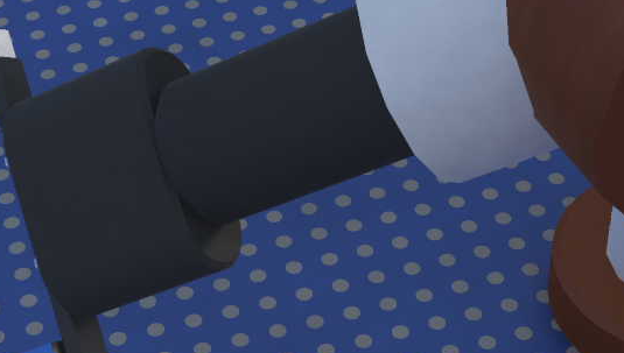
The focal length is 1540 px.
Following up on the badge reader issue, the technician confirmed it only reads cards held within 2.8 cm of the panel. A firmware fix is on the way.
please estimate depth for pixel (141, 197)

About 46.9 cm

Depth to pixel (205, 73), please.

About 46.5 cm

